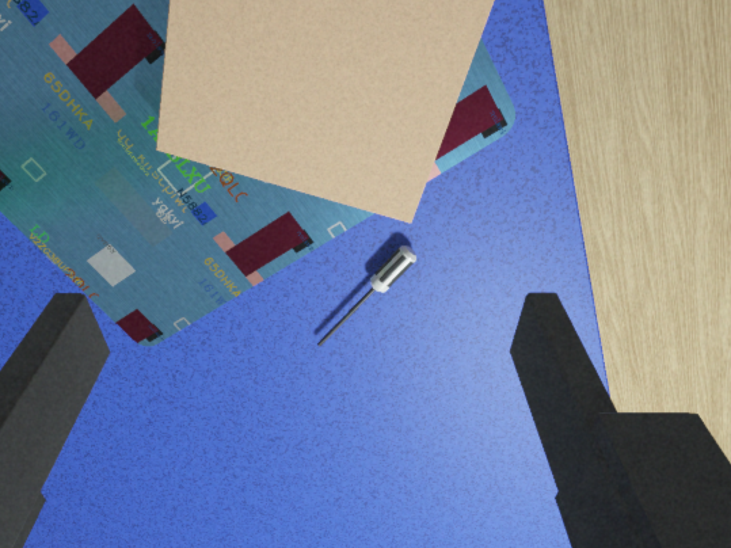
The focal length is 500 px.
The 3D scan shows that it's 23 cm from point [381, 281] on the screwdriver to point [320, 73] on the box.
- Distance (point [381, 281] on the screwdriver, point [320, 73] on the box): 23 cm
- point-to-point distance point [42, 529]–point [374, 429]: 62 cm
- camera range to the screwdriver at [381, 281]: 56.2 cm
